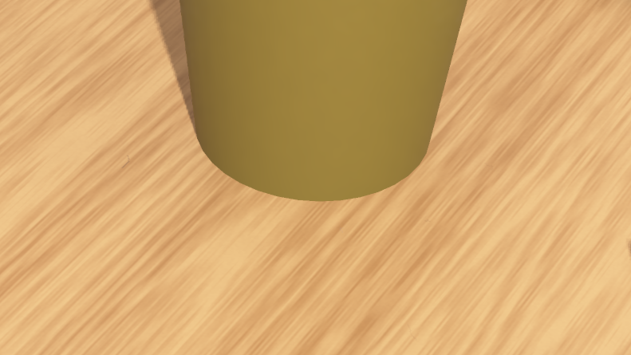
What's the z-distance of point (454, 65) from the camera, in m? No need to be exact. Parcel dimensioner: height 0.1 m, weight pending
0.55
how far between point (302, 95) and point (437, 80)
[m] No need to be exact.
0.03
